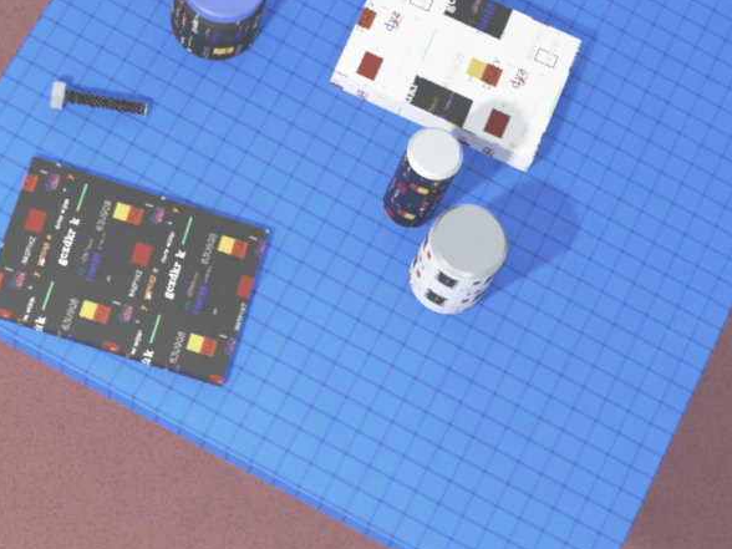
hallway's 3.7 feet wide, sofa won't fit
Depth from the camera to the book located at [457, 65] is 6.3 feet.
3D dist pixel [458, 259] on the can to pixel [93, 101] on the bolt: 1.1 feet
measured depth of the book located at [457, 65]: 6.3 feet
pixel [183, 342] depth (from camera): 5.9 feet
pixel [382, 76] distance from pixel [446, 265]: 0.7 feet
